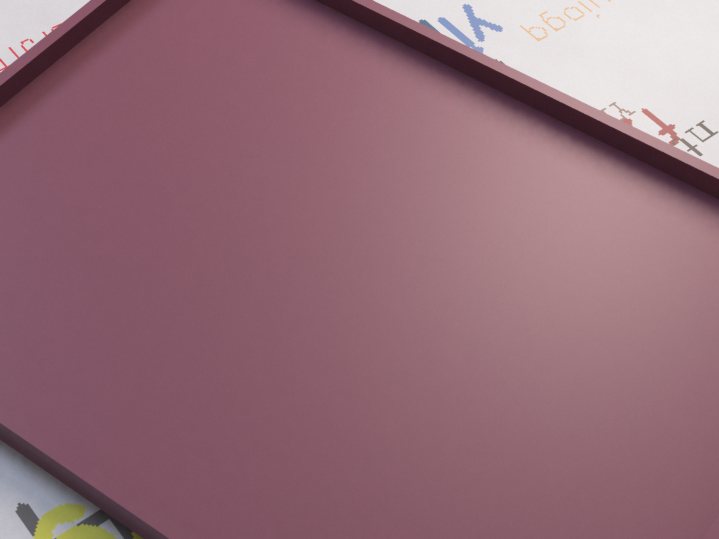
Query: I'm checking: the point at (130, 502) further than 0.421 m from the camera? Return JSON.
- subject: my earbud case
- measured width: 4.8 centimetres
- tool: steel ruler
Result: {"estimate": false}
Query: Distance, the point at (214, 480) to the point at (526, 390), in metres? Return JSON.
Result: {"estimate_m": 0.081}
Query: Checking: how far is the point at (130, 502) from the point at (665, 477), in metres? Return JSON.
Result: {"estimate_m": 0.127}
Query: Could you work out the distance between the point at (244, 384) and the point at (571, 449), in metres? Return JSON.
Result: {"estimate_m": 0.082}
